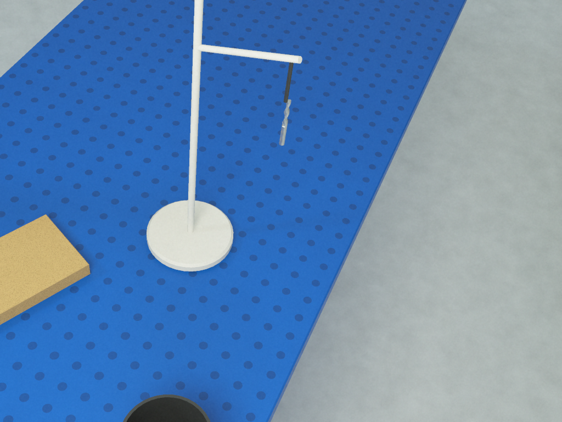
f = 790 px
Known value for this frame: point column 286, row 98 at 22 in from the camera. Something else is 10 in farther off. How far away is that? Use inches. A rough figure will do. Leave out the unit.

32

